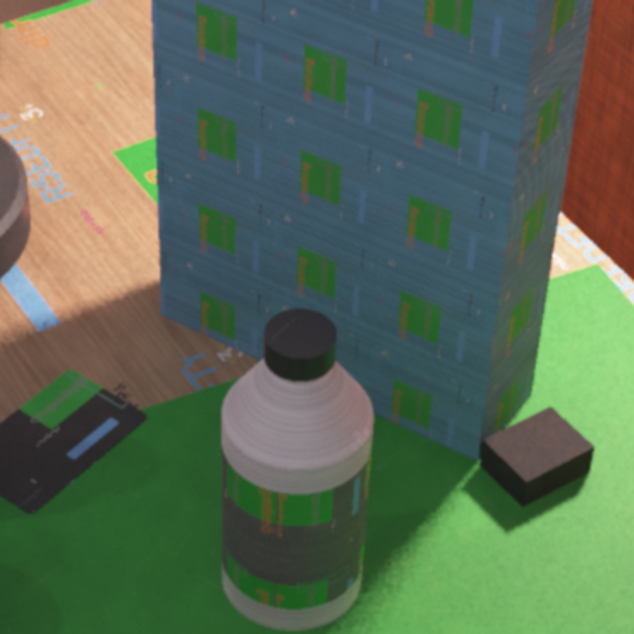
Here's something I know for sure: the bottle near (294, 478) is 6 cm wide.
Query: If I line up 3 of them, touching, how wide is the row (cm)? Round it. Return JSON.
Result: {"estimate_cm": 18}
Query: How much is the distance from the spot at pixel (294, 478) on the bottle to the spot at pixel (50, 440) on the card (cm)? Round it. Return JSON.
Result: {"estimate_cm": 19}
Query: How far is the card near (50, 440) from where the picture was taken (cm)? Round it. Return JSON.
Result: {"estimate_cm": 97}
